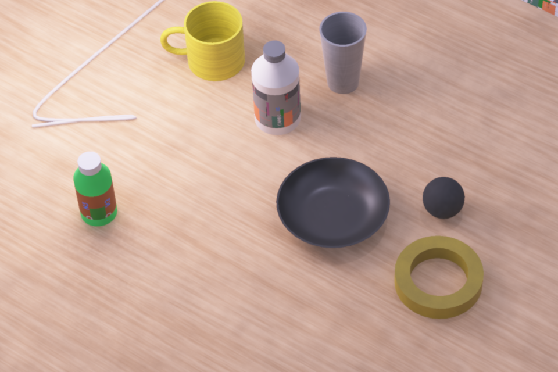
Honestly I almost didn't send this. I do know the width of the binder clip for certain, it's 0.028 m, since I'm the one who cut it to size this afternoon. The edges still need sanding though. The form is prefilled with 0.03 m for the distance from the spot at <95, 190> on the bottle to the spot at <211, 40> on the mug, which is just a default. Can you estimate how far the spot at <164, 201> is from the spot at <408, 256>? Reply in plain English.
About 0.35 m apart.
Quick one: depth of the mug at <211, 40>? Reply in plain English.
Roughly 2.51 m.
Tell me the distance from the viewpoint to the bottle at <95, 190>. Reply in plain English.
The depth is 2.26 m.
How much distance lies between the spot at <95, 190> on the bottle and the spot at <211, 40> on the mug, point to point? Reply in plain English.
About 0.37 m, straight-line.
